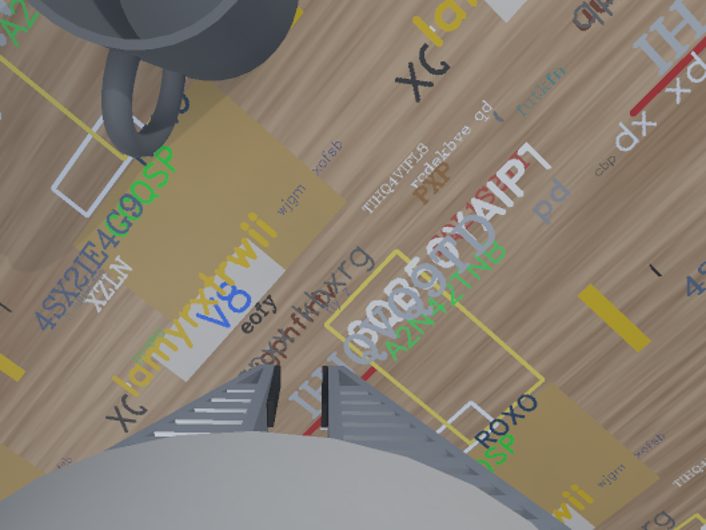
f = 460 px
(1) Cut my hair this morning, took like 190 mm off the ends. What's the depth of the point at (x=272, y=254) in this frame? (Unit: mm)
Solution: 245 mm.
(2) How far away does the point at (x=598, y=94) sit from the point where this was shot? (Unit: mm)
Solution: 229 mm.
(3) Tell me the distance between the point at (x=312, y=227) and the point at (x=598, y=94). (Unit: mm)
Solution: 153 mm.
